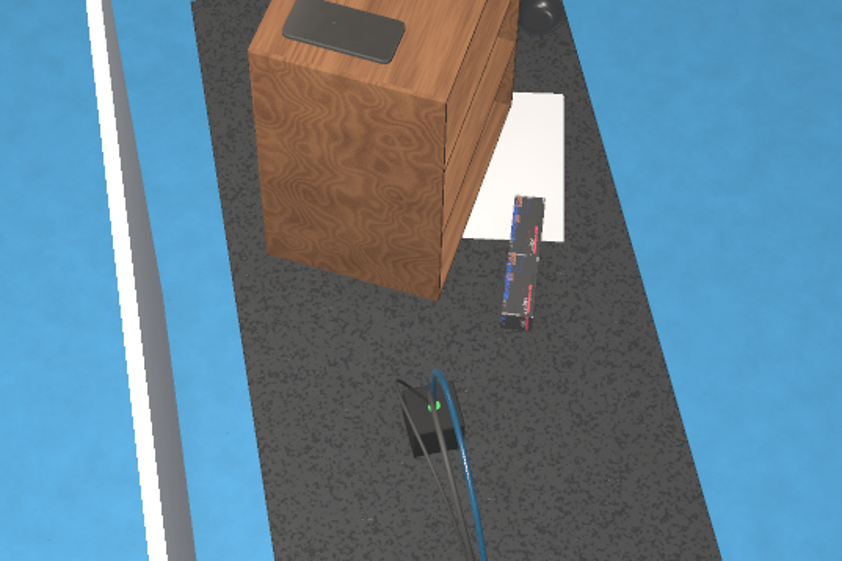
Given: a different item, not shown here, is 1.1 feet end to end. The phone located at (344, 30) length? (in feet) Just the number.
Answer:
0.5
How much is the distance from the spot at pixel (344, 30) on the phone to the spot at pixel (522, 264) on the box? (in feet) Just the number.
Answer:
1.7
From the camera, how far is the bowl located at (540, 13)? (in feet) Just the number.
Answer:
10.6
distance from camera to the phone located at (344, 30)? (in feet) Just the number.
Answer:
8.5
